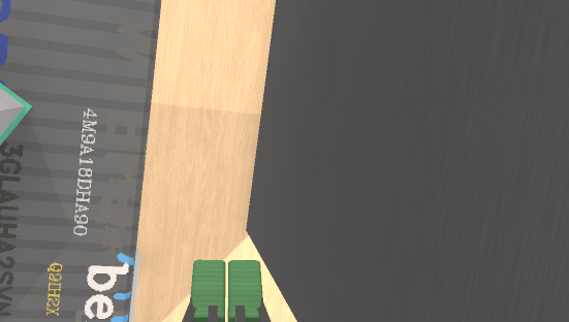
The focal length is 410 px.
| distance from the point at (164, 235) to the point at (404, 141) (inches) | 29 |
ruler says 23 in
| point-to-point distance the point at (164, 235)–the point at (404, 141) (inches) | 23 |
